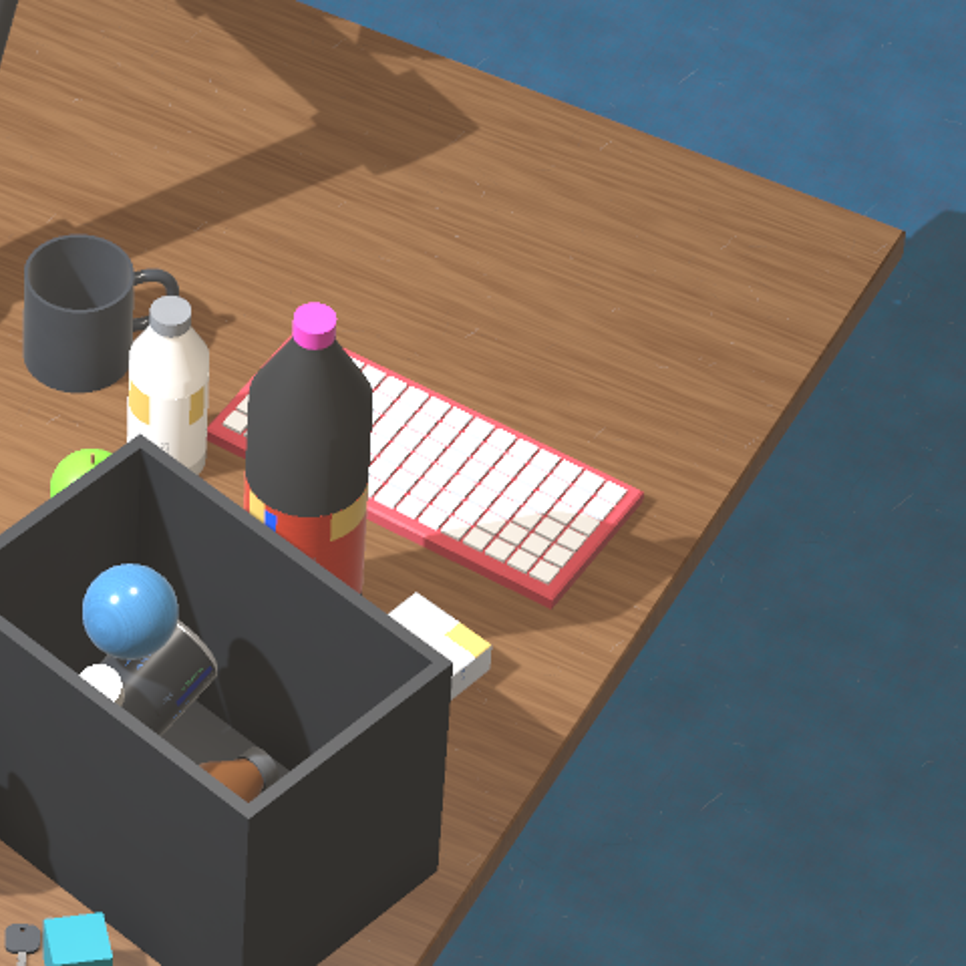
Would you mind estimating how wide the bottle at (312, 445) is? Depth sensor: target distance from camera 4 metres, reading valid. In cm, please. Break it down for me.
Distance ≈ 400.0 cm (given)
Endpoints: (245, 444), (370, 451)
Size in pixels = √((370 - 245)² + (451 - 444)²) = 125 px
Focal length ≈ 7340 px
True size = distance × size in pixels / focal length = 400.0 × 125 / 7340 = 6.8 cm
